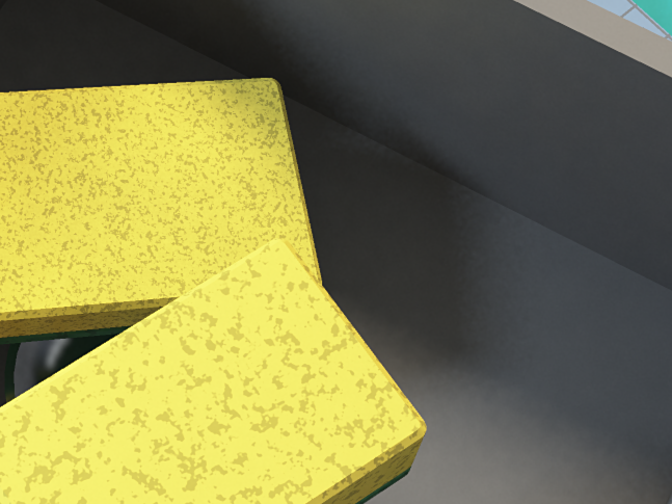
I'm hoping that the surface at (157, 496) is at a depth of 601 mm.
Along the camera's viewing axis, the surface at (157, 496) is 666 mm out.
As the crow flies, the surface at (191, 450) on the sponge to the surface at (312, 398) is 36 mm.
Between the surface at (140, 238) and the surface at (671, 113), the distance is 165 mm.
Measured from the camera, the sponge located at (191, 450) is 673 mm away.
